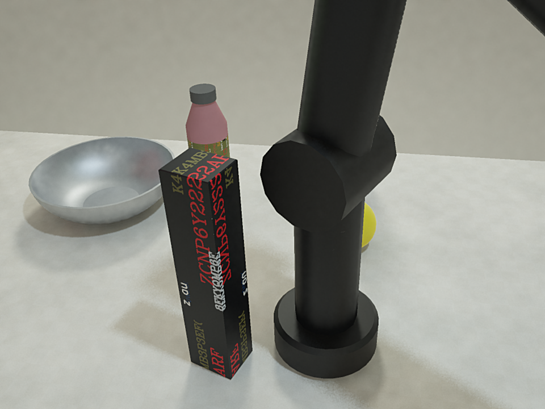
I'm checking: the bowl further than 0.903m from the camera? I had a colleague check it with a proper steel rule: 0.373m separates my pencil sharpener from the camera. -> no
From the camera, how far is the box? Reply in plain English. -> Estimated at 0.402m.
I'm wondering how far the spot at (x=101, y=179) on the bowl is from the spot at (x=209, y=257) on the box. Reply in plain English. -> Approximately 0.391m.
